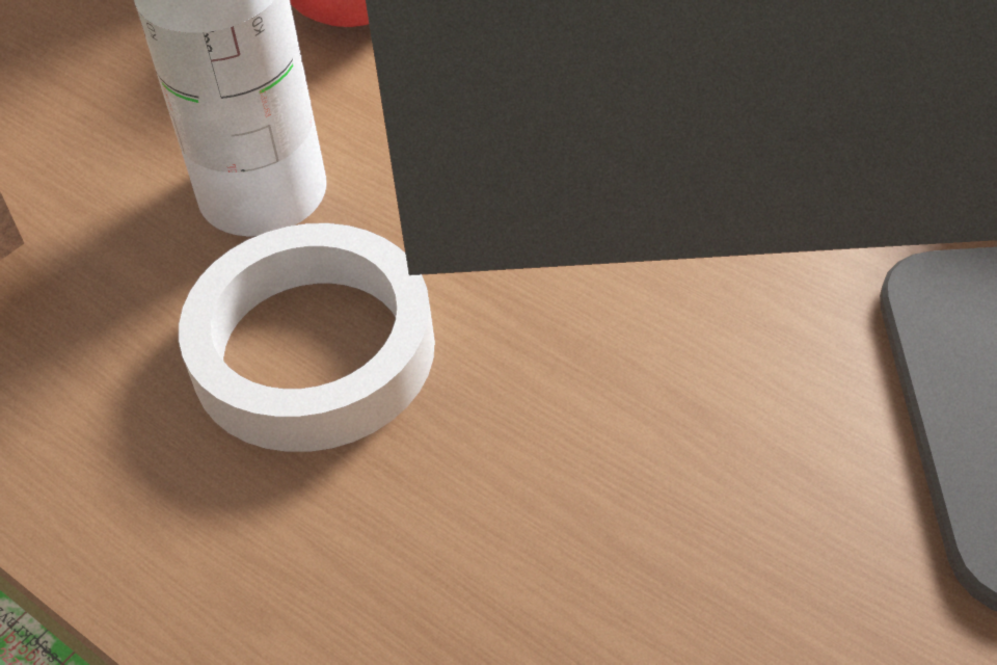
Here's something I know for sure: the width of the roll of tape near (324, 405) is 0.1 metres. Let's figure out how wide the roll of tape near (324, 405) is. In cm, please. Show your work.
Physical span = 10.0 cm, as given
Answer: 10.0 cm
